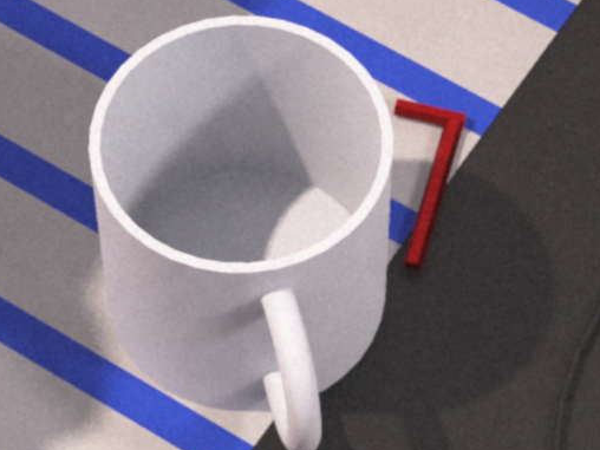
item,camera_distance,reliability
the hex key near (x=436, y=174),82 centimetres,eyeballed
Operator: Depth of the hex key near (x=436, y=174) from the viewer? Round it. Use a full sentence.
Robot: Seen from the camera, the hex key near (x=436, y=174) lies at a depth of 92 centimetres.
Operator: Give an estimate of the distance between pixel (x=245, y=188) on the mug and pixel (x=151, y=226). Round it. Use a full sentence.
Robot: The Euclidean distance from pixel (x=245, y=188) on the mug to pixel (x=151, y=226) measures 3 centimetres.
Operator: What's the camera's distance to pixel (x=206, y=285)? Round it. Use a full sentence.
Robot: The range from the camera to pixel (x=206, y=285) is 82 centimetres.
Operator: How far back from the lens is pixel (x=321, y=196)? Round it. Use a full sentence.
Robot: The camera sees pixel (x=321, y=196) at a depth of 92 centimetres.
